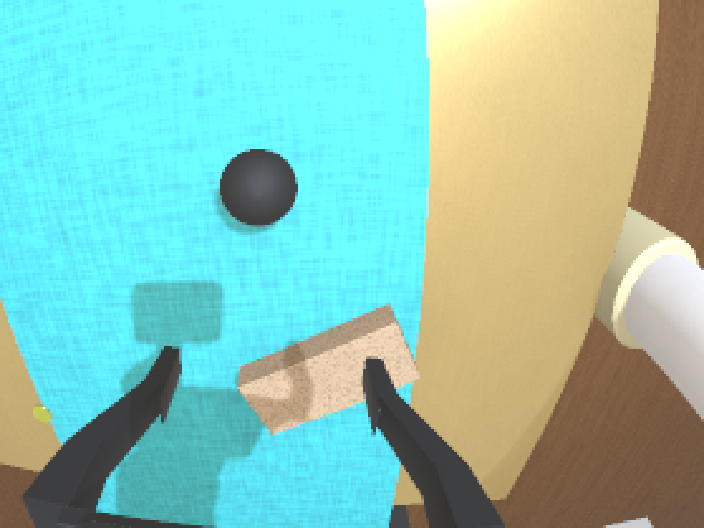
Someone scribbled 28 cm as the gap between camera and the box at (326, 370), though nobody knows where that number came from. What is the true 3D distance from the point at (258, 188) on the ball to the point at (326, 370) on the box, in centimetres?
12.3 cm
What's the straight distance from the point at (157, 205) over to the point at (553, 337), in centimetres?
28.6 cm
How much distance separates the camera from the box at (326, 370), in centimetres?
27.6 cm
